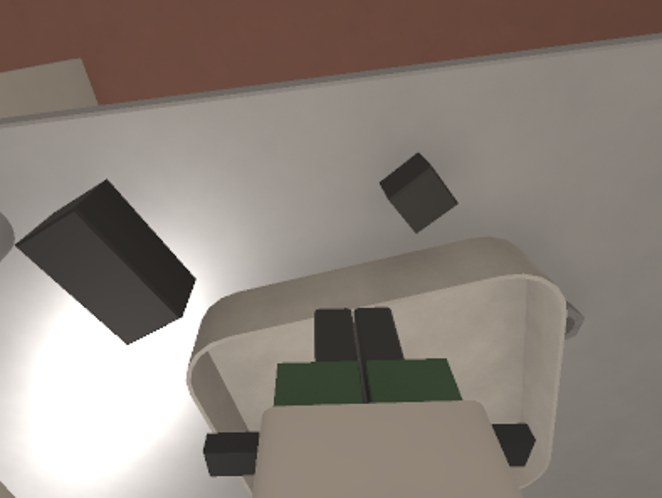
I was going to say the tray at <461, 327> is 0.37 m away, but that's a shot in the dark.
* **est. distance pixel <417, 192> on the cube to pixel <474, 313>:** 0.14 m.
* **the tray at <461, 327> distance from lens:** 0.33 m.
